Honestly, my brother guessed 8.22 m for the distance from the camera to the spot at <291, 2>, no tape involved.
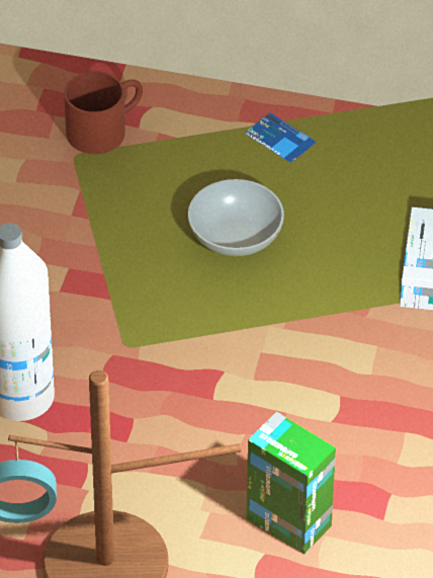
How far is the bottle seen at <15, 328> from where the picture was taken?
3.94 m

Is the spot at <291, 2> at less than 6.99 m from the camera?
yes

